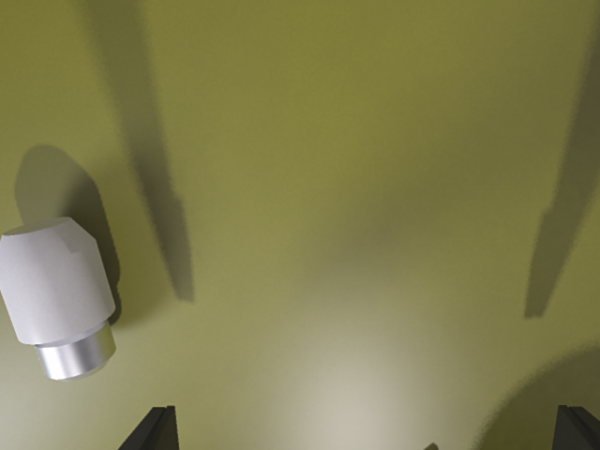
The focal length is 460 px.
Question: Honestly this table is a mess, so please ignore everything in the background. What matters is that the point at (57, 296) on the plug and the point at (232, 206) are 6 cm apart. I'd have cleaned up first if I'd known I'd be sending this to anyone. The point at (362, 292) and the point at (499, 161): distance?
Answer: I get 6 cm.

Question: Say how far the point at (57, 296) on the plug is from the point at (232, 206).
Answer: The answer is 6 cm.

